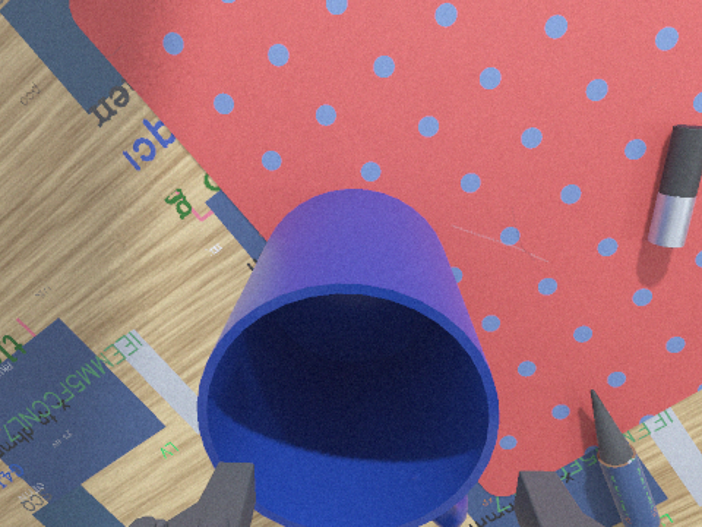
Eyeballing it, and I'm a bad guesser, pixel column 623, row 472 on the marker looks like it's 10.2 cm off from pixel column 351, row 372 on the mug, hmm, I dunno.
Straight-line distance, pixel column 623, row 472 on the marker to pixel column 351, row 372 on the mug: 14.2 cm.
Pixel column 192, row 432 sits 31.2 cm from the camera.
